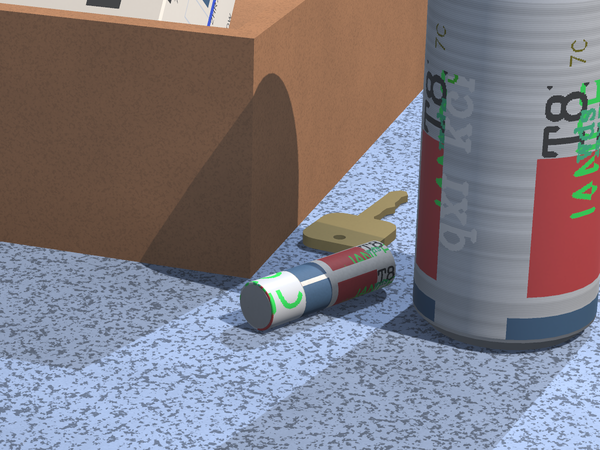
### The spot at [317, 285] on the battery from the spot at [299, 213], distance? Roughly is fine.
0.08 m.

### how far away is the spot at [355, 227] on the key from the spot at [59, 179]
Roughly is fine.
0.1 m.

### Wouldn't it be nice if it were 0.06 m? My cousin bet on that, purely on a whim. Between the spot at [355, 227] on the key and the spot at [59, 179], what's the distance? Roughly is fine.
0.1 m.

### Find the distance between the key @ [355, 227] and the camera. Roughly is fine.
0.6 m.

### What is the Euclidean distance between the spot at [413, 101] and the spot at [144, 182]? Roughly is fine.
0.2 m.

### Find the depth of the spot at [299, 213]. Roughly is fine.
0.61 m.

